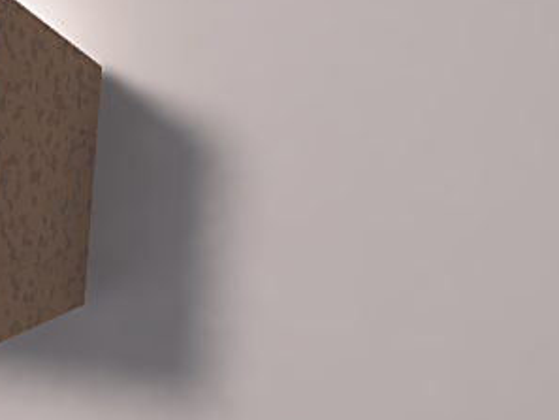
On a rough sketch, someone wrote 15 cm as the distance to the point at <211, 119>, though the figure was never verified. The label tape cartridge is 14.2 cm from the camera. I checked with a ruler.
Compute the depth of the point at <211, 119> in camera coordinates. Roughly 22.8 cm.
